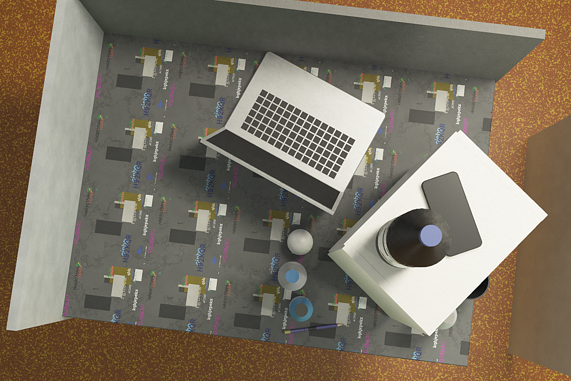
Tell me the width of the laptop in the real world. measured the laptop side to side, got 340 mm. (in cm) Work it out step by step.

True span ~ 34.0 cm (from the question)
No estimate is needed, so the answer is 34.0 cm.
